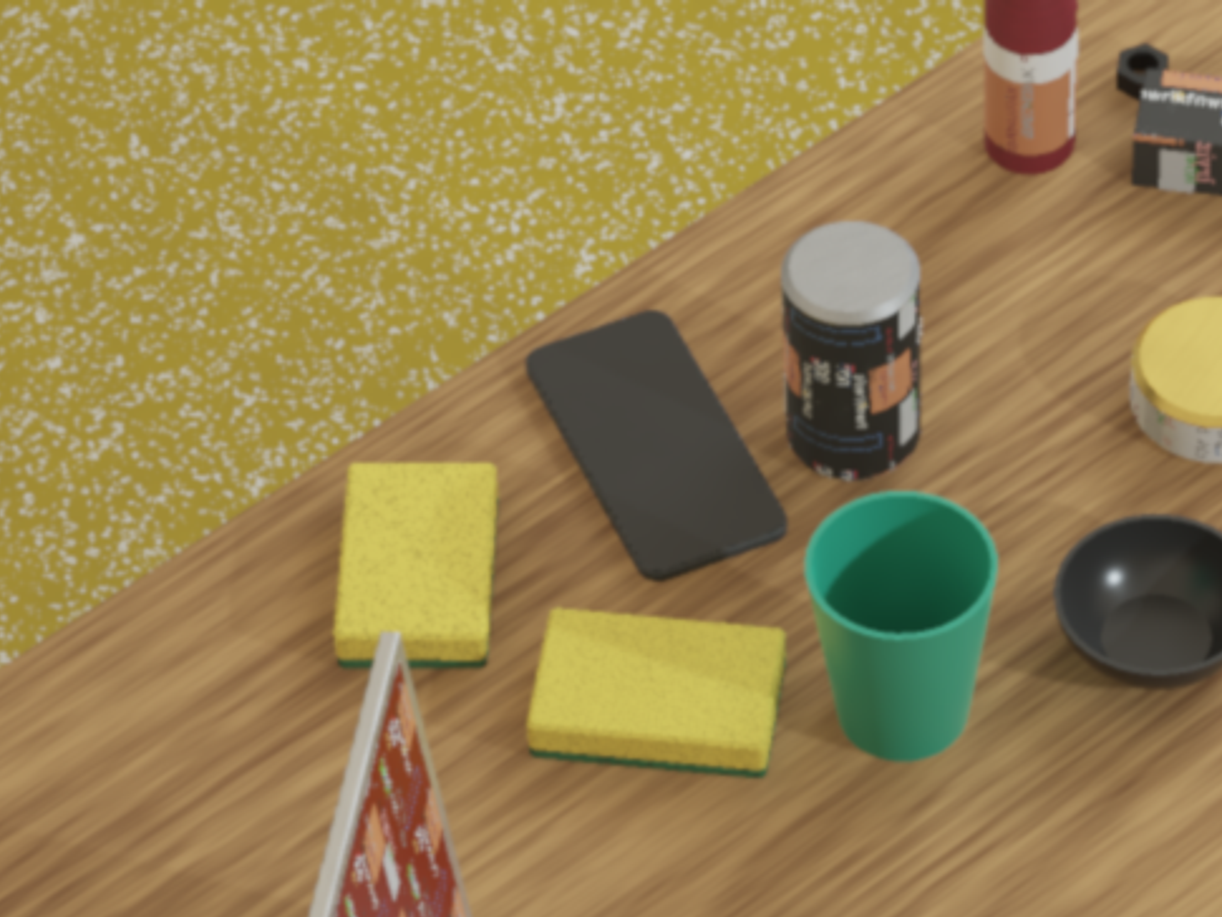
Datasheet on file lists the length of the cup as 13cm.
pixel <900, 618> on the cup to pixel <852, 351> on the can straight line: 13cm
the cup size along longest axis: 13cm
